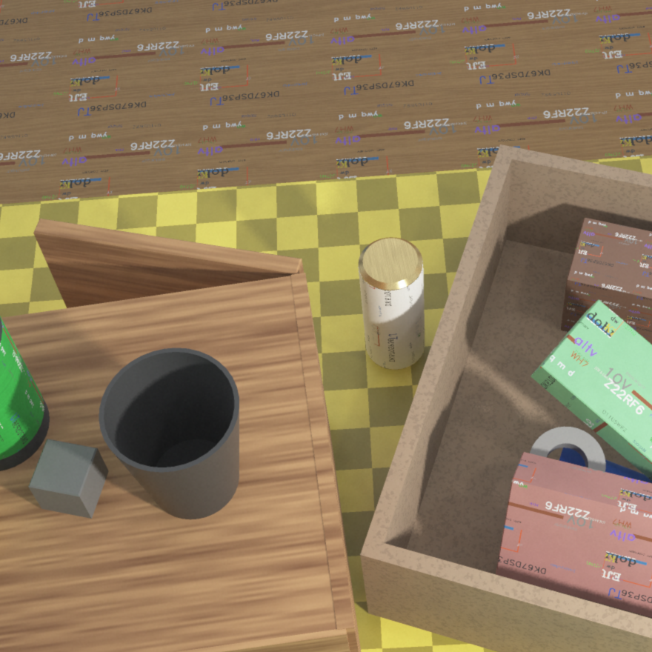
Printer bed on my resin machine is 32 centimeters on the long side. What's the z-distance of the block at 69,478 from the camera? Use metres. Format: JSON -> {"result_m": 0.819}
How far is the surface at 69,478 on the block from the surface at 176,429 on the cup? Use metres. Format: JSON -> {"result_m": 0.078}
